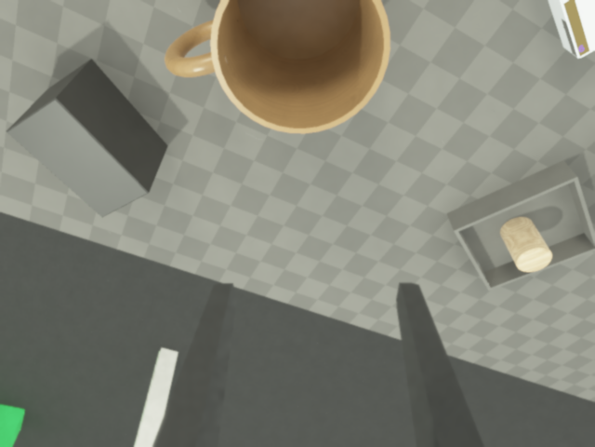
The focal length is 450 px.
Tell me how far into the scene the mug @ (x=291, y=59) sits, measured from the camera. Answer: 31.6 centimeters.
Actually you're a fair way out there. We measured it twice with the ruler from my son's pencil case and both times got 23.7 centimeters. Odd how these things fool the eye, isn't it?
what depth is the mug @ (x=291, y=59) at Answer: 23.7 centimeters.
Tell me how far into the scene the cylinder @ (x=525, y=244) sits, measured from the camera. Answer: 29.1 centimeters.
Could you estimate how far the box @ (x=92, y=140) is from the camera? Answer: 21.6 centimeters.
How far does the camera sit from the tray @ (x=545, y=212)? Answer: 30.8 centimeters.
